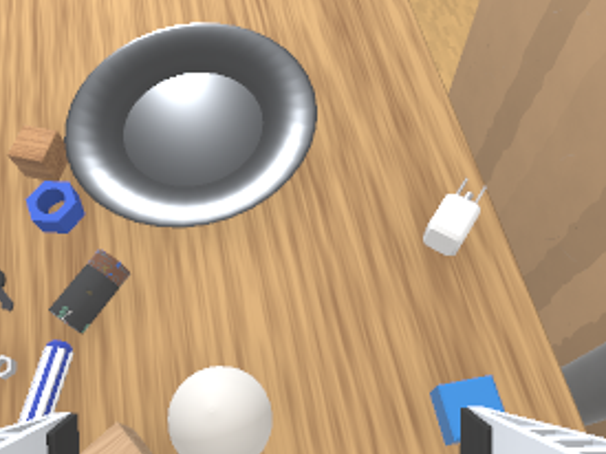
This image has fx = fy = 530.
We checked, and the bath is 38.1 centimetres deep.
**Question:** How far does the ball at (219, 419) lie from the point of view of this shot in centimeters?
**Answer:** 25 centimetres

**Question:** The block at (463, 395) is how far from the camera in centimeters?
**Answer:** 28.7 centimetres

